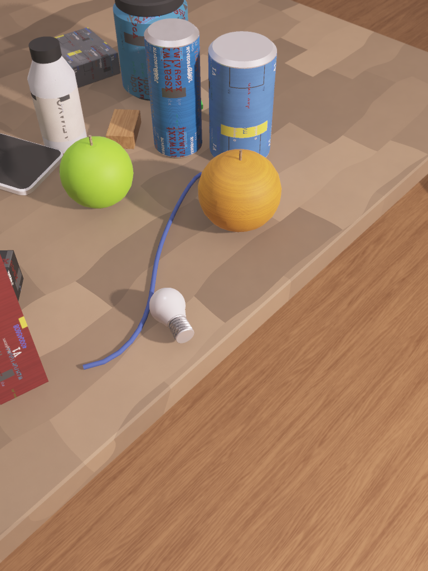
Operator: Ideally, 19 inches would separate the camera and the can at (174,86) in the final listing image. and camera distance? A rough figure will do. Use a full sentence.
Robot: The distance between the lens and the can at (174,86) is 24 inches.
